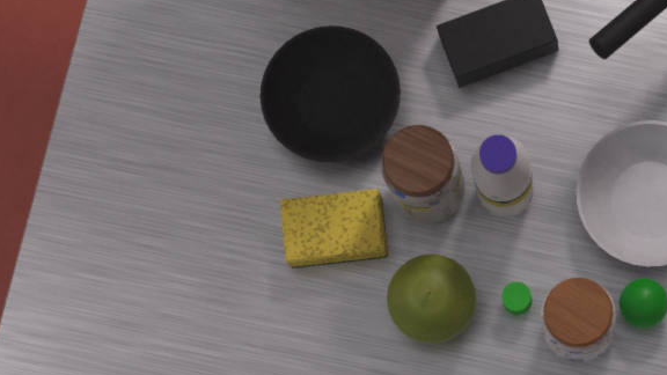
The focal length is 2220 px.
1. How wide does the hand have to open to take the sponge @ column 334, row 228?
0.06 metres
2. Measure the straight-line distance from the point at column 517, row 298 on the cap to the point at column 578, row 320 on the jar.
0.09 metres
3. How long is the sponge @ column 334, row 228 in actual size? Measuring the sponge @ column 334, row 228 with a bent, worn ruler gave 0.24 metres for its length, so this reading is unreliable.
0.09 metres
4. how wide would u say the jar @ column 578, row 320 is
0.06 metres
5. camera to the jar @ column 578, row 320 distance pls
1.82 metres
